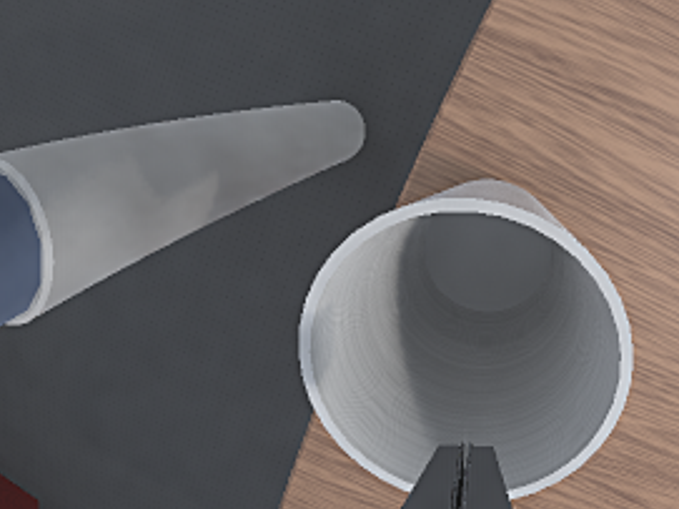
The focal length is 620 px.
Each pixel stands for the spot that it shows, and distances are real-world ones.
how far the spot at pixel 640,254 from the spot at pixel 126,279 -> 98.3 centimetres
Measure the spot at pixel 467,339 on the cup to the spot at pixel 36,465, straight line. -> 139.5 centimetres
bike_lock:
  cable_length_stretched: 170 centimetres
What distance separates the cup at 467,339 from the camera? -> 23.3 centimetres
